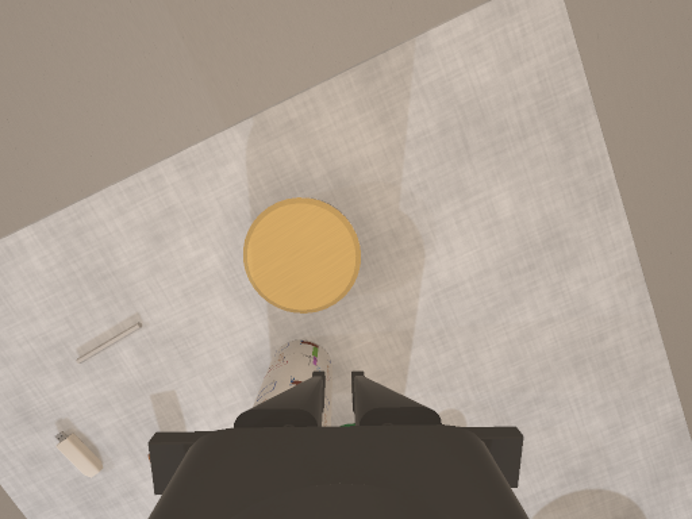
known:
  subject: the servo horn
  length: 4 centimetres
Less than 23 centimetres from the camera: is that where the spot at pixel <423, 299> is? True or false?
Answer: false
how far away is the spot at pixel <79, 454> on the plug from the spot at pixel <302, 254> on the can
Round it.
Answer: 27 centimetres
